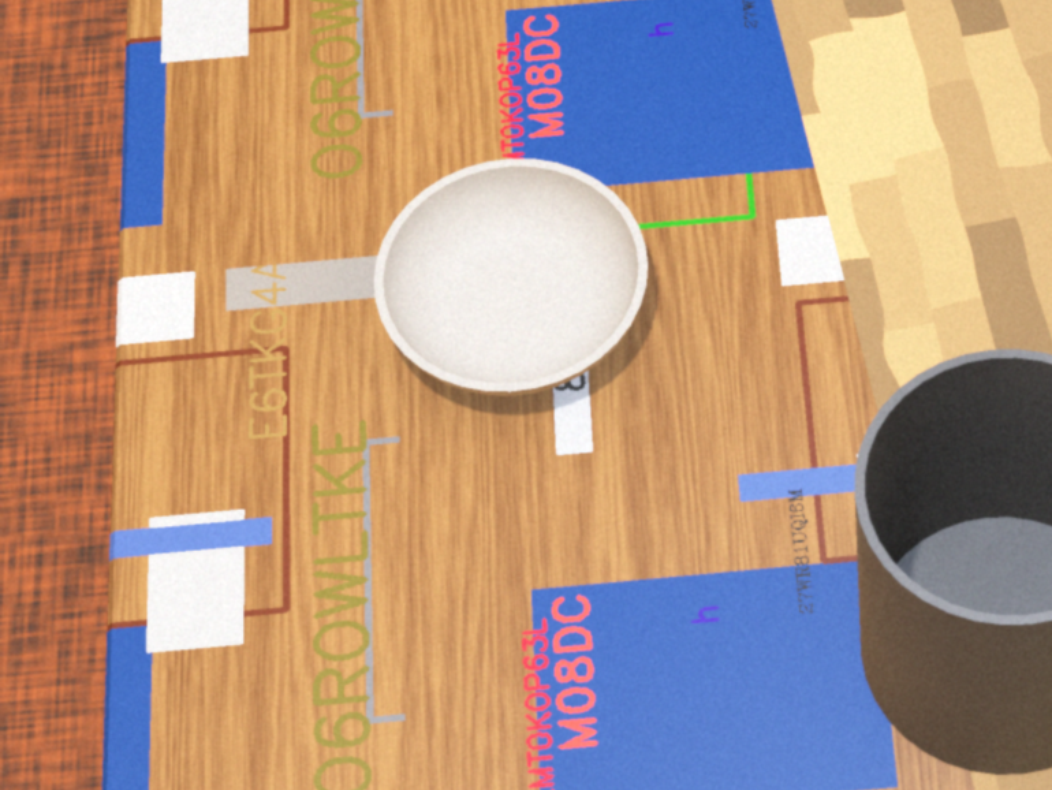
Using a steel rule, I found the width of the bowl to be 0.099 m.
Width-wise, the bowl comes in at 0.099 m.
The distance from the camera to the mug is 1.181 m.
